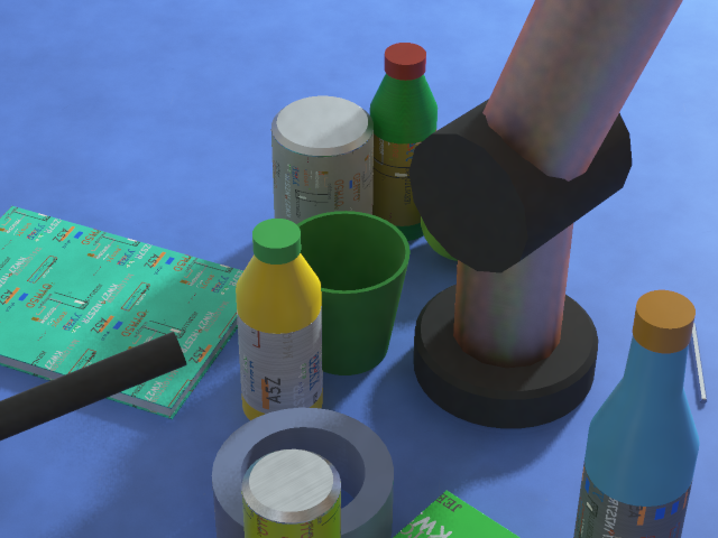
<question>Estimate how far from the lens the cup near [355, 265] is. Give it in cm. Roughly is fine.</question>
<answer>It's roughly 113 centimetres from the lens.</answer>
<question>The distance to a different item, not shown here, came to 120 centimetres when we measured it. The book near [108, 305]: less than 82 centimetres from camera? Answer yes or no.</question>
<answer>No.</answer>
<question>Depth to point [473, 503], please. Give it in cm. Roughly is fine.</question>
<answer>Approximately 102 centimetres.</answer>
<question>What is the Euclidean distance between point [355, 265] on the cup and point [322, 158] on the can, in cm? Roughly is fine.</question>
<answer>roughly 8 centimetres</answer>
